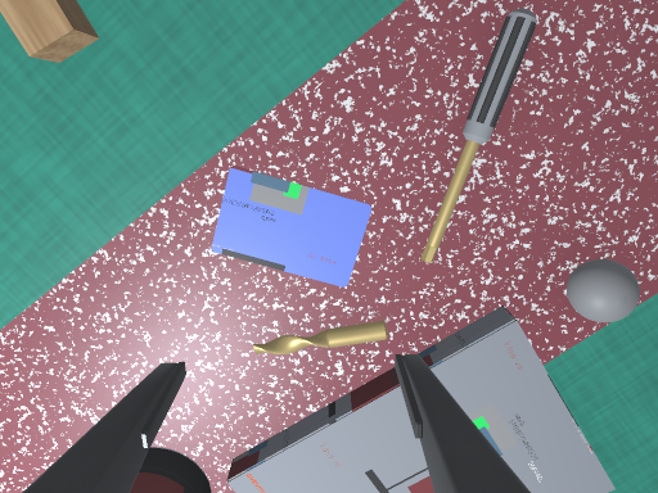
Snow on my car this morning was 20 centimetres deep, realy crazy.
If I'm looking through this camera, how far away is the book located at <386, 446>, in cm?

Approximately 29.5 centimetres.

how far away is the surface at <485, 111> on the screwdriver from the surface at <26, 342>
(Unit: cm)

Roughly 31.1 centimetres.

